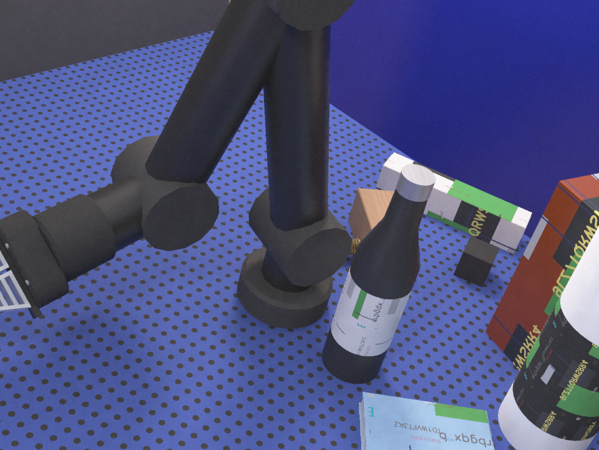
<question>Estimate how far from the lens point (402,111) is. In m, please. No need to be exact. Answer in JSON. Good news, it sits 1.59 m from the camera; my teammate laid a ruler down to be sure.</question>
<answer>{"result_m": 1.59}</answer>
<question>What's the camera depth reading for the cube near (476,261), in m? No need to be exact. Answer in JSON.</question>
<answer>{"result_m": 0.99}</answer>
